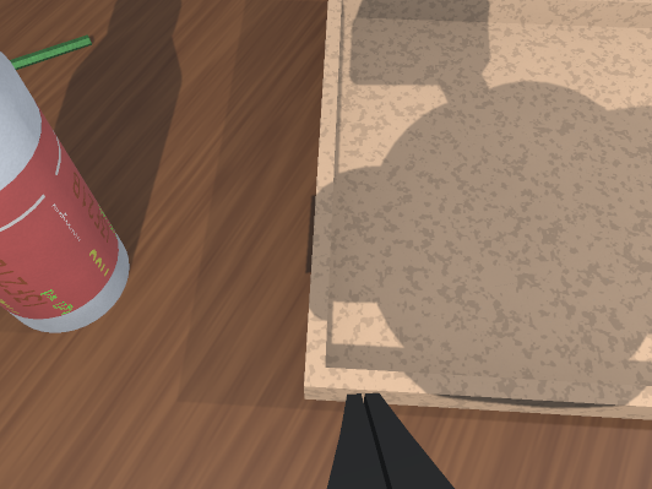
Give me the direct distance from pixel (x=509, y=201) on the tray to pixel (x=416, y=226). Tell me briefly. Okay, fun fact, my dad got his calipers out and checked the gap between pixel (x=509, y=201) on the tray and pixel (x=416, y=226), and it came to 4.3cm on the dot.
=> Straight-line distance, pixel (x=509, y=201) on the tray to pixel (x=416, y=226): 4.3cm.
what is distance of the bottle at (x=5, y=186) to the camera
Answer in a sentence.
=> In camera coordinates, the bottle at (x=5, y=186) has a depth of 14.2cm.
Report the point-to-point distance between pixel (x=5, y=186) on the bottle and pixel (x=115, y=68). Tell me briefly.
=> Straight-line distance, pixel (x=5, y=186) on the bottle to pixel (x=115, y=68): 15.9cm.
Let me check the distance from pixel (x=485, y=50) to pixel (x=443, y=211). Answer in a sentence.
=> The straight-line distance between pixel (x=485, y=50) and pixel (x=443, y=211) is 10.2cm.
